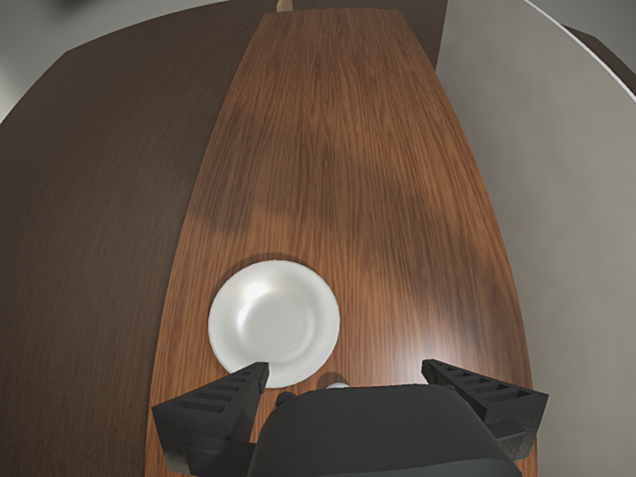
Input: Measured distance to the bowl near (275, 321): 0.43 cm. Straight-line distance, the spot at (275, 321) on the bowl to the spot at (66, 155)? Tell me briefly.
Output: Straight line: 247.6 cm.
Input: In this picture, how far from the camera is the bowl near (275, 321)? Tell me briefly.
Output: That 0.43 cm doesn't fit this picture. I'd estimate 44.2 cm.
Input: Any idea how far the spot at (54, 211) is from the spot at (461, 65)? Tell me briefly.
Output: Around 239.3 cm.
